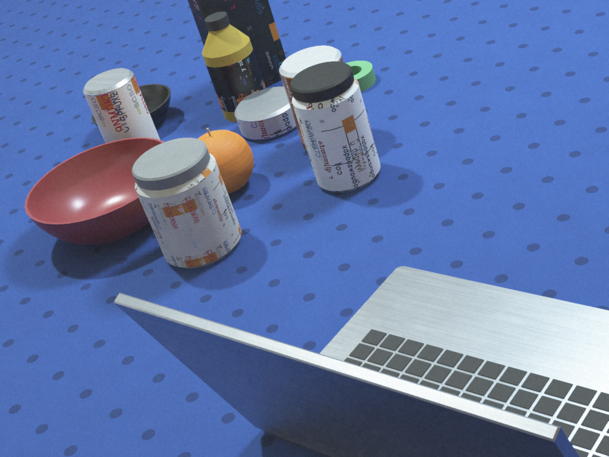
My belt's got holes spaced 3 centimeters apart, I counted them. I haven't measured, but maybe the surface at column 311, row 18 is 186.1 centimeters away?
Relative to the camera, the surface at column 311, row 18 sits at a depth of 153.8 centimeters.
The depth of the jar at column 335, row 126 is 102.5 centimeters.
